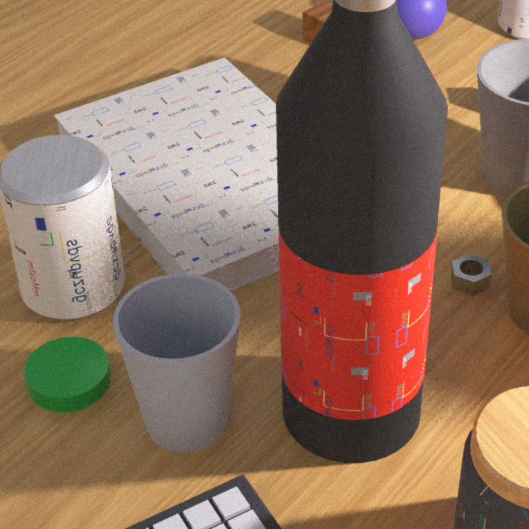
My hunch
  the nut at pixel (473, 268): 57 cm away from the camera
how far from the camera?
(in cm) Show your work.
Real size ~ 2.8 cm
Opposite edges: (451, 275), (491, 275)
Apparent size = 491 - 451 = 40 px
Focal length ~ 1210 px
Distance = focal length * real size / apparent size = 1210 * 2.8 / 40 = 84.7 cm
